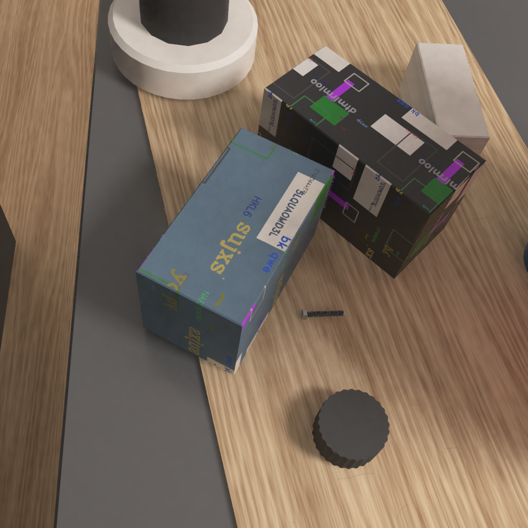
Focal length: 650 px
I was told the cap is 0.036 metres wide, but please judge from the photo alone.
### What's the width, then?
0.044 metres.

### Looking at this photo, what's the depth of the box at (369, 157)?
0.393 metres.

